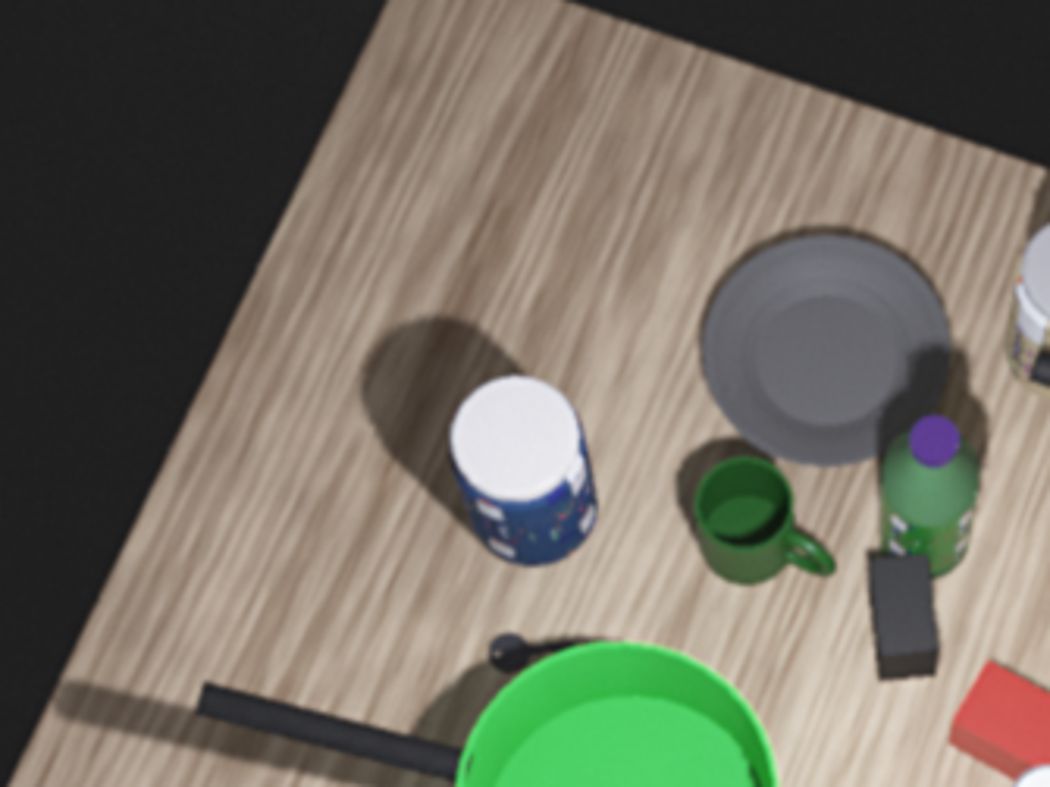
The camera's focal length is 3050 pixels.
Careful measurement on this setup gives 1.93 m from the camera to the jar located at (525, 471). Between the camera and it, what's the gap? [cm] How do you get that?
Depth ~ 193.0 cm, as given
There's nothing to calculate: the depth is 193.0 cm.
